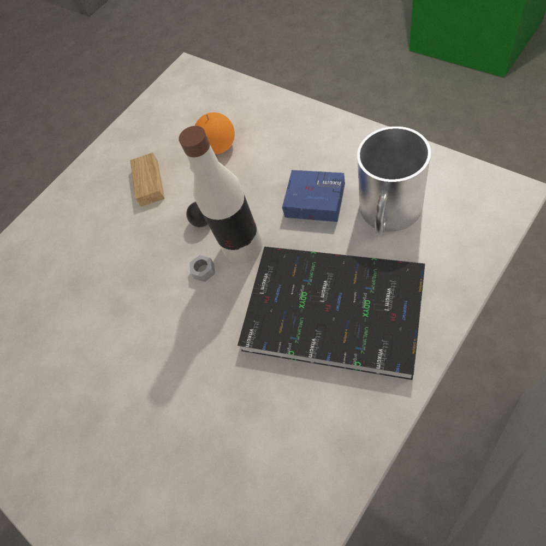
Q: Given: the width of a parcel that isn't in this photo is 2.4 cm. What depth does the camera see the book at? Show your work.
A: True size ≈ 15.2 cm
Edge pixels: (325, 364), (337, 254)
Size in pixels = sqrt((337 - 325)^2 + (364 - 254)^2) = 111 px
Focal length ≈ 480 px
Depth = focal length * true size / size in pixels = 480 * 15.2 / 111 = 65.7 cm
